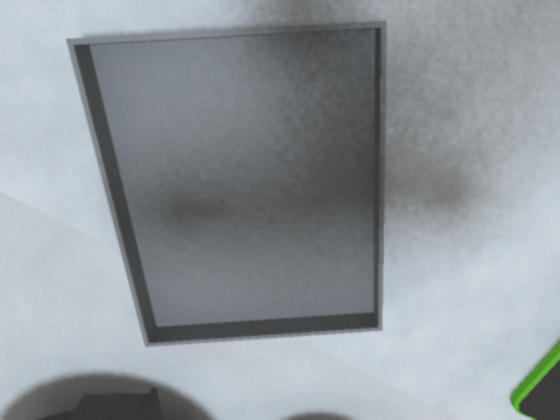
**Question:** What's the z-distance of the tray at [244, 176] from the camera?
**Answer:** It's roughly 199 mm from the lens.

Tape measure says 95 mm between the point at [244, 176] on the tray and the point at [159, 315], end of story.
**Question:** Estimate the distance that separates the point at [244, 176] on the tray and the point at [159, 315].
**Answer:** Based on your figure, 95 mm.

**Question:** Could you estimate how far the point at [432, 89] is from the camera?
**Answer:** That's 183 mm.

